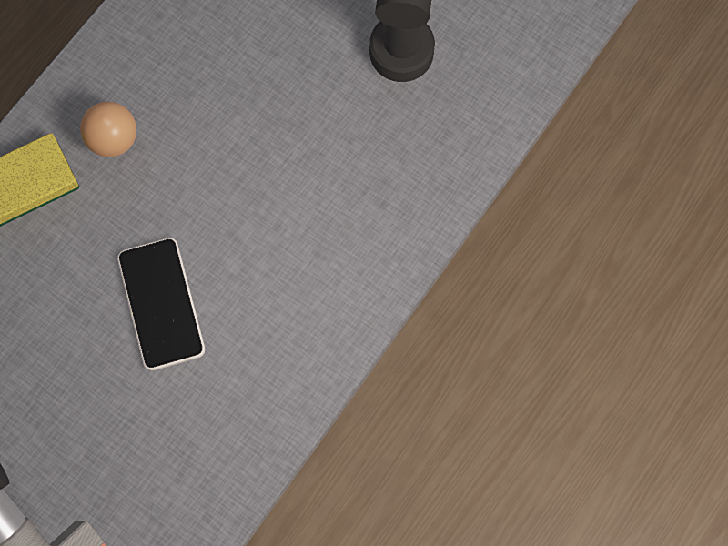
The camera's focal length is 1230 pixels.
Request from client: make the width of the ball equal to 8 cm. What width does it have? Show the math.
Distance ≈ 146.6 cm
Edges: (80, 129), (136, 129)
Size in pixels = 136 − 80 = 56 px
Physical size = distance × size in pixels / focal length = 146.6 × 56 / 1230 = 6.7 cm
